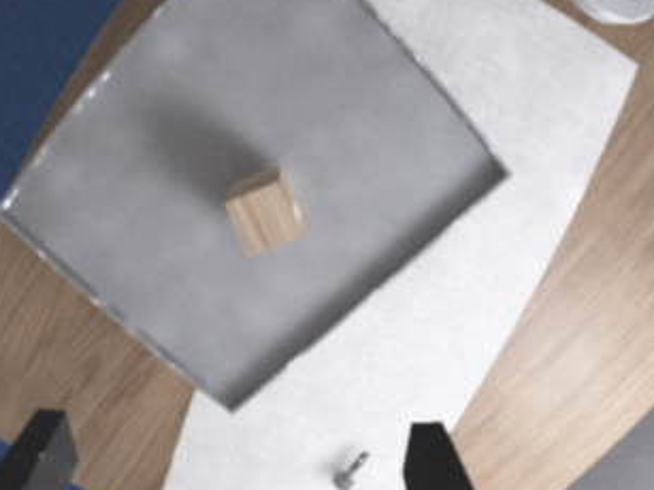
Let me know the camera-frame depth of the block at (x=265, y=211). Approx. 0.305 m
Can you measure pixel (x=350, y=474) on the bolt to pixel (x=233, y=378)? Approx. 0.134 m
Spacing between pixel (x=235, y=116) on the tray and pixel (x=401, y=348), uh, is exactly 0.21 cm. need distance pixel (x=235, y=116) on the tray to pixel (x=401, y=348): I think there's been a mix-up: it looks like 0.211 m, not 0.21 cm.
